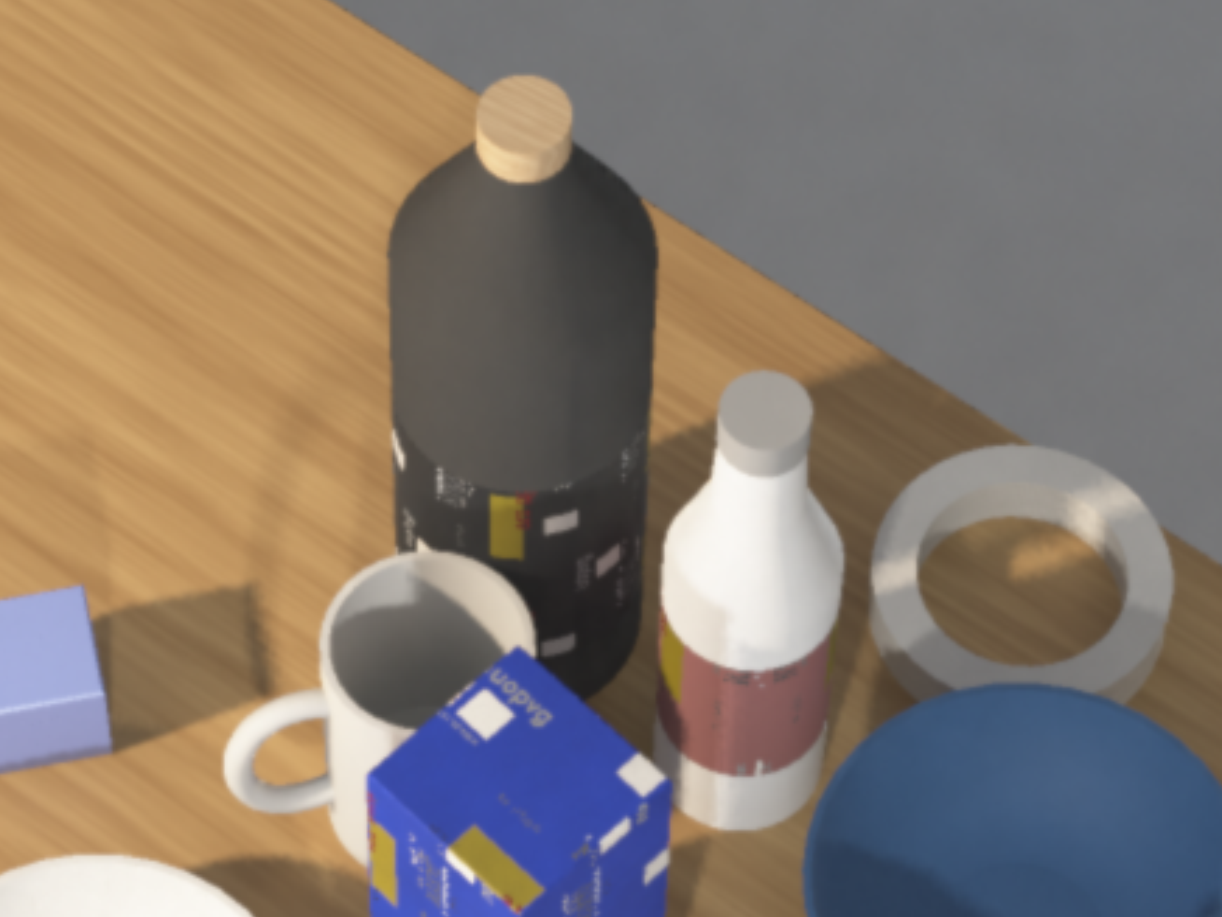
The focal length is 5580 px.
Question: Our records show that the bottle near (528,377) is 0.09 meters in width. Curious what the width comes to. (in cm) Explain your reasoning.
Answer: Actual size ~ 9.0 cm (given)
No estimate is needed, so the answer is 9.0 cm.
